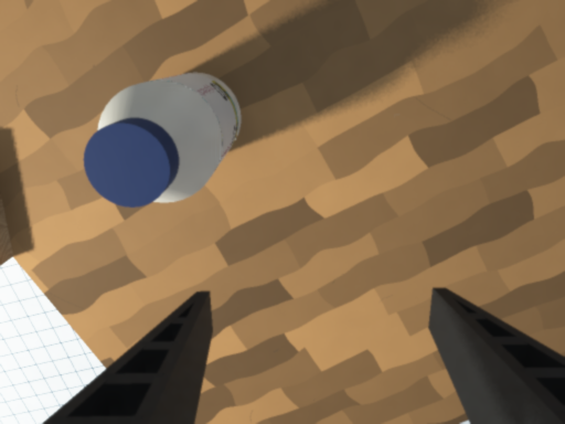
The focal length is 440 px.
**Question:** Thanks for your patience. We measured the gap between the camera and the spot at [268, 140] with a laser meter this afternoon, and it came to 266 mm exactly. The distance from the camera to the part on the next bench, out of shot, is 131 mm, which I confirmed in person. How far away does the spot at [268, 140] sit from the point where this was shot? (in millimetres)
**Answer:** 266 mm.

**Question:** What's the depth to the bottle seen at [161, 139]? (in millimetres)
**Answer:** 151 mm.

